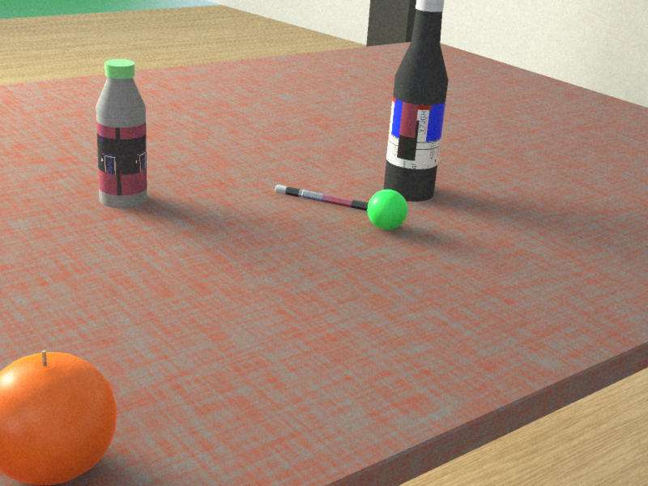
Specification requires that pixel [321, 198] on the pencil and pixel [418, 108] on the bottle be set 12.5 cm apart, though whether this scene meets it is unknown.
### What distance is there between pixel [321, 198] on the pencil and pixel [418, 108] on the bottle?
14.6 cm.

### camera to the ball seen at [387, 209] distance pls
94.8 cm.

